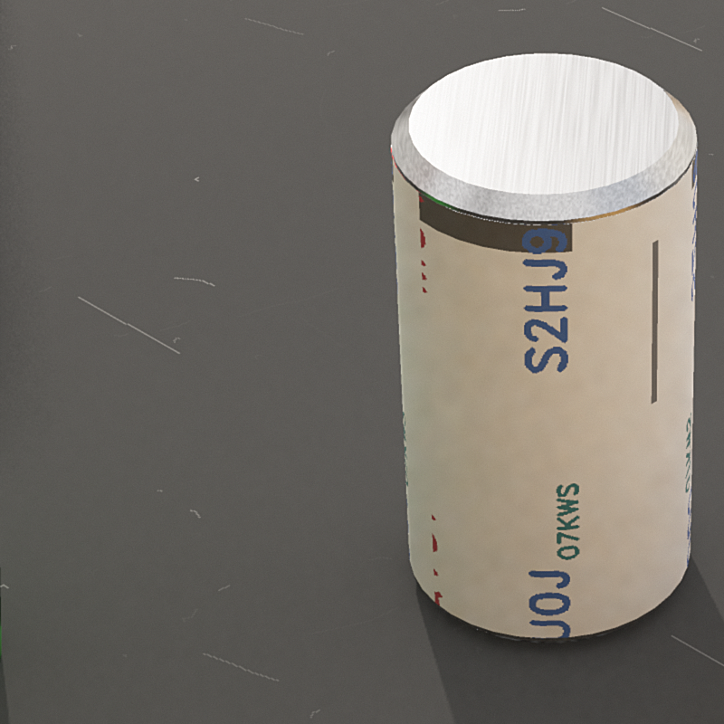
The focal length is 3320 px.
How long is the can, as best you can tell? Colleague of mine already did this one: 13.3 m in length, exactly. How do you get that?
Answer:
13.3 m can't be right, so I'll go by the picture.
Distance ≈ 74.5 cm
Edges: (544, 53), (544, 643)
Size in pixels = 643 - 53 = 590 px
Physical size = distance * size in pixels / focal length = 74.5 * 590 / 3320 = 13.2 cm
